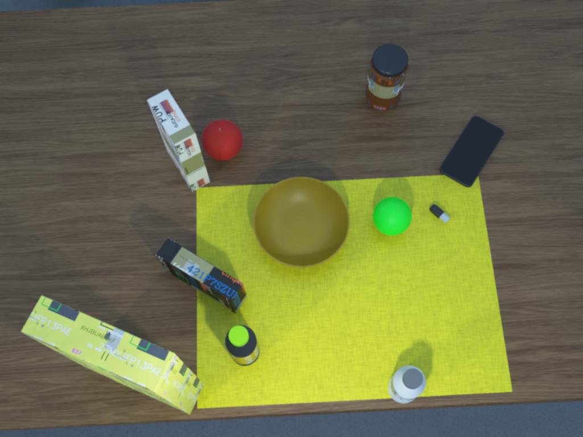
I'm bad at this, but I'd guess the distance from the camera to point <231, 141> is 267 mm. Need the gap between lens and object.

1285 mm.

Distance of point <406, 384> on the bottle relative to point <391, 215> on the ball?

298 mm.

